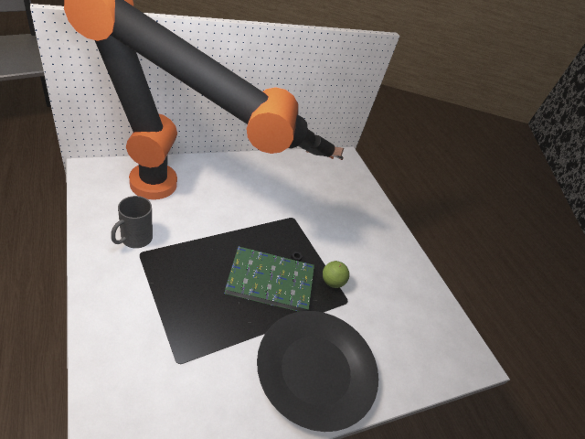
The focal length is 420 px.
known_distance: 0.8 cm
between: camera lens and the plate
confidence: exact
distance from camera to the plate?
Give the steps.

0.8 cm can't be right, so I'll go by the picture.
Physical size ≈ 26.5 cm
Endpoints: (258, 371), (377, 371)
Size in the image = 377 − 258 = 119 px
Distance = focal length × physical size / size in the image = 420 × 26.5 / 119 = 93.5 cm
